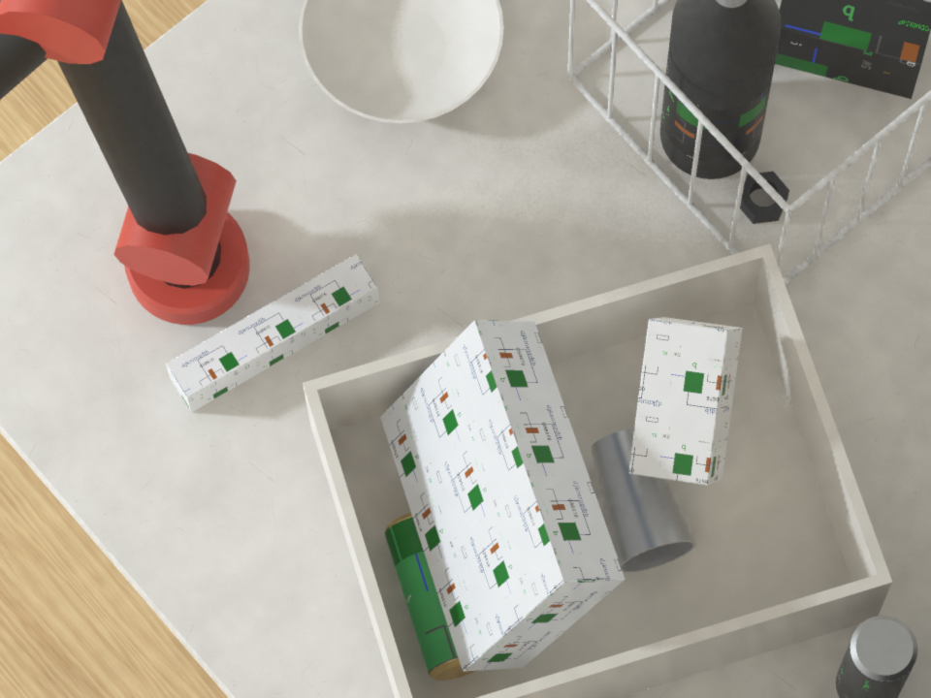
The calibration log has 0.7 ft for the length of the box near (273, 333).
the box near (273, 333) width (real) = 0.2 ft
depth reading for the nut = 10.7 ft
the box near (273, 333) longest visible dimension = 0.7 ft
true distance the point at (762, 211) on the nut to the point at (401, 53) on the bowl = 1.3 ft
